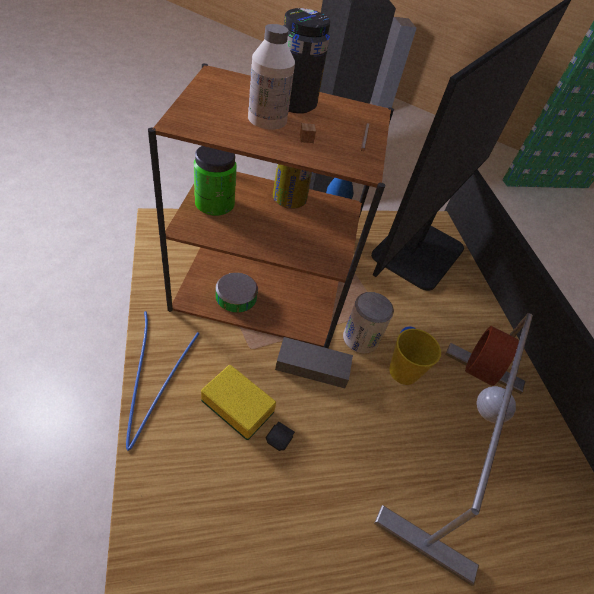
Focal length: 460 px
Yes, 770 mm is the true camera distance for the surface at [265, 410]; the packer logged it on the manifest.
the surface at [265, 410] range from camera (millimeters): 770
